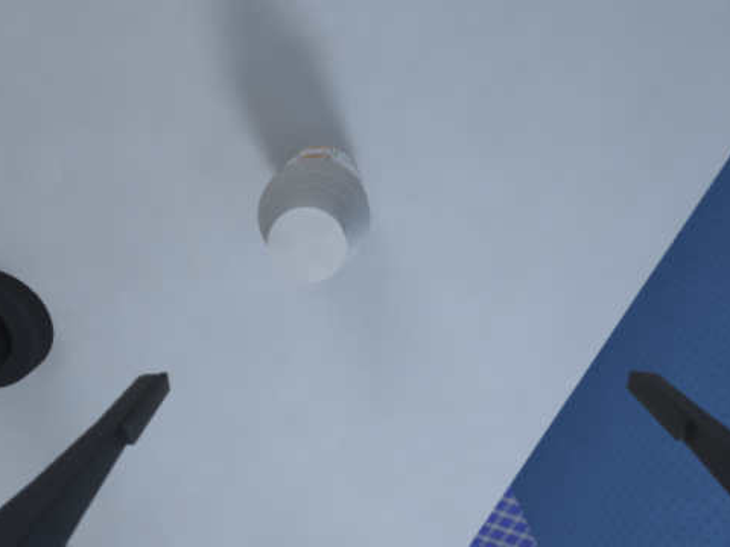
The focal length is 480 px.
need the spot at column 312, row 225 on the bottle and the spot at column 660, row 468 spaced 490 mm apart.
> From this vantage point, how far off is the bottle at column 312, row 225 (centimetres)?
17.9 centimetres
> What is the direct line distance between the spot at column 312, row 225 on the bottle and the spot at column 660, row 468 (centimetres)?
60.7 centimetres
